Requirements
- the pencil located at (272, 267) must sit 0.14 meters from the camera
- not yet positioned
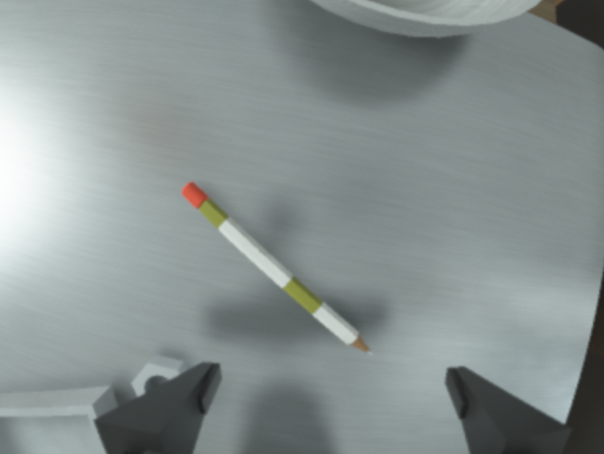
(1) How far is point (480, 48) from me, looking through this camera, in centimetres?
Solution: Approximately 19.3 centimetres
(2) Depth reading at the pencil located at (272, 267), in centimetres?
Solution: Approximately 18.1 centimetres
